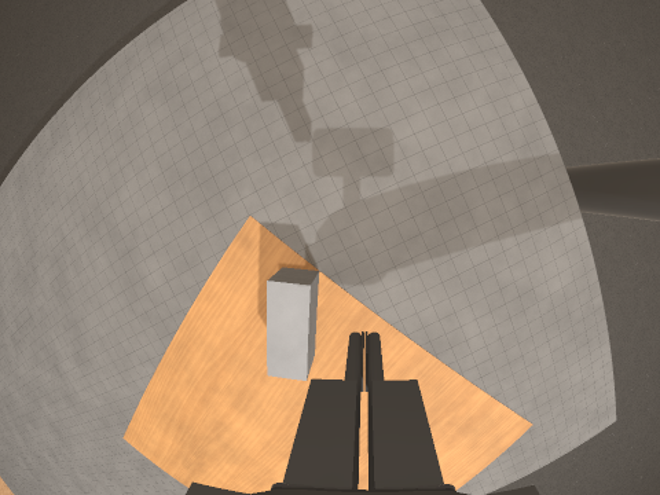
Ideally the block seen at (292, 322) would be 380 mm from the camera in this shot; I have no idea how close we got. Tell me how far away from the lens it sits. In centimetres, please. 28.2 centimeters or so.
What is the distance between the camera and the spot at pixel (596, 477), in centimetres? That's 134.6 centimeters.
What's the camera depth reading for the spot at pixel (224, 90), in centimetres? Its depth is about 31.2 centimeters.
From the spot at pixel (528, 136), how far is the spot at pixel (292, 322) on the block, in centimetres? It comes to 29.6 centimeters.
